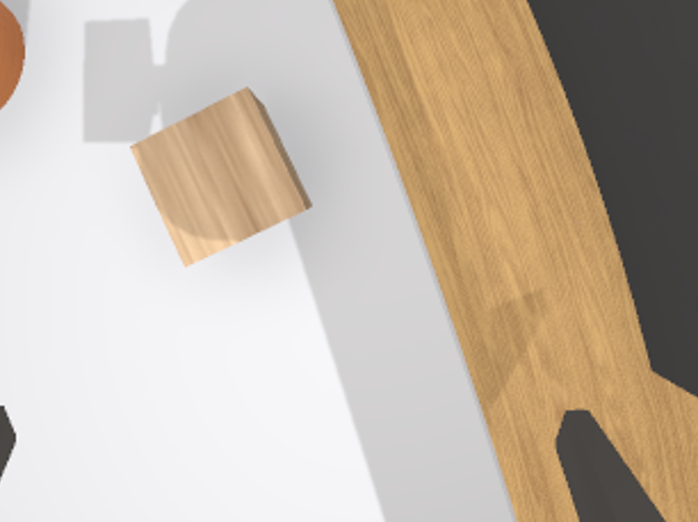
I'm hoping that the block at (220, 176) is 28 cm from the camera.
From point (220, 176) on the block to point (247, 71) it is 7 cm.
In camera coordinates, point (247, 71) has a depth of 26 cm.
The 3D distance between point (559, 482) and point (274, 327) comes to 85 cm.
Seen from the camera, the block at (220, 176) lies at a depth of 21 cm.
